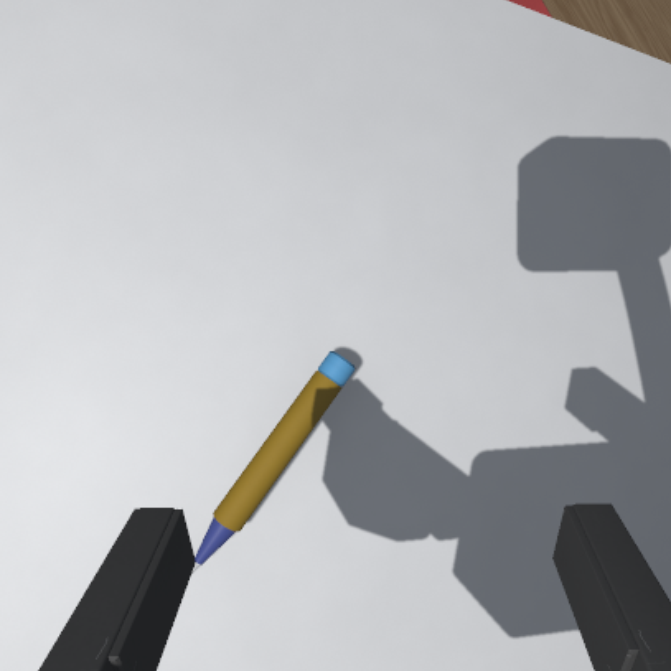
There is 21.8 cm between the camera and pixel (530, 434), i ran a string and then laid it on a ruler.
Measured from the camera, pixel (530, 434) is 21.8 cm away.
